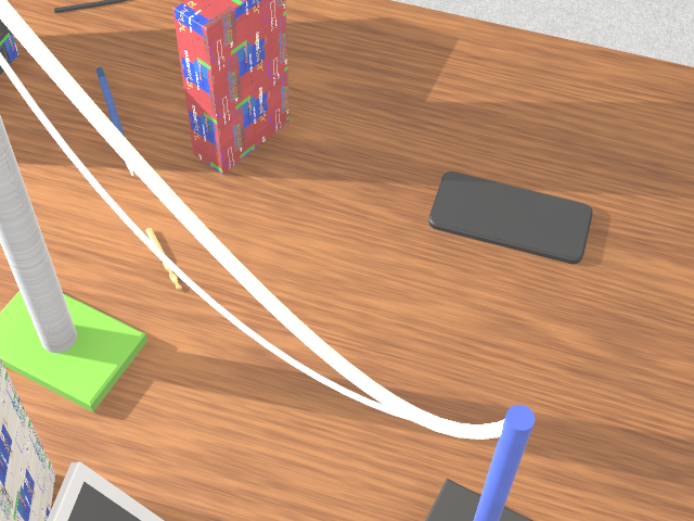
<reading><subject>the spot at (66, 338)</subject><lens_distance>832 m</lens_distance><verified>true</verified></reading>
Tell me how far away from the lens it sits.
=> I think there's been a mix-up: it looks like 832 mm, not 832 m.
